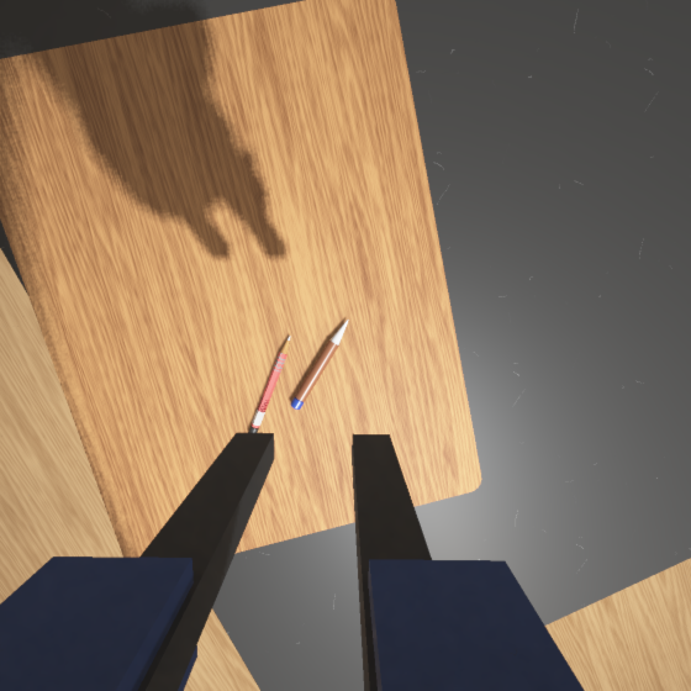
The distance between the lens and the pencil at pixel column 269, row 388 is 29 cm.
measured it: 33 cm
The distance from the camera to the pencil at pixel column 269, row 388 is 33 cm.
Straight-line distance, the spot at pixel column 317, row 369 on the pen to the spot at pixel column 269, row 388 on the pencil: 5 cm.
